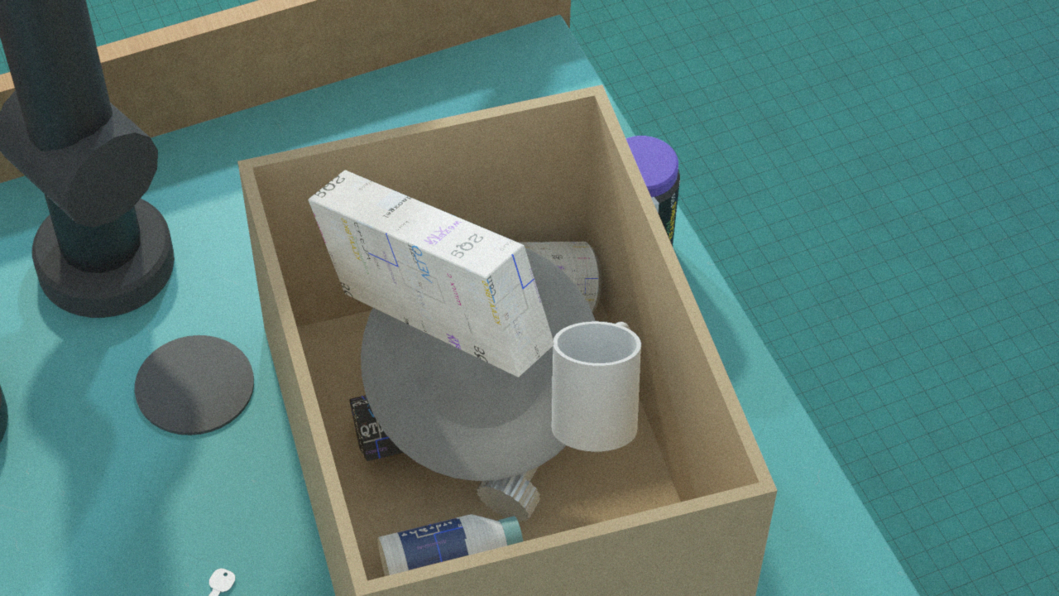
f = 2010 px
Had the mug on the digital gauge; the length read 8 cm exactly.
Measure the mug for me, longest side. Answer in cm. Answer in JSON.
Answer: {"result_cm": 8}
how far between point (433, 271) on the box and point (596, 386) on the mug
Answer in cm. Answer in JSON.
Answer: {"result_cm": 12}
